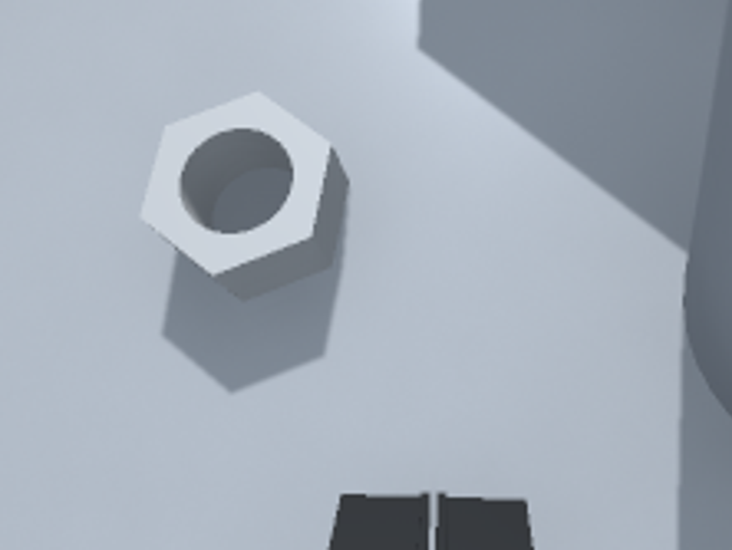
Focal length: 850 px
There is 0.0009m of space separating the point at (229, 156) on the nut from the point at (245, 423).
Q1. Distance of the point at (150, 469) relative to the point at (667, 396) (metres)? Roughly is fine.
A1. Roughly 0.08m.

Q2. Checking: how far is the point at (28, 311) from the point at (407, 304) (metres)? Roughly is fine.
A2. Roughly 0.06m.

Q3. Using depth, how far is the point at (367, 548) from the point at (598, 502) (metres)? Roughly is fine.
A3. Roughly 0.04m.

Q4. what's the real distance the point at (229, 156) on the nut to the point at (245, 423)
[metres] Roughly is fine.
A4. Roughly 0.04m. The 0.0009m figure must have the wrong number or unit.

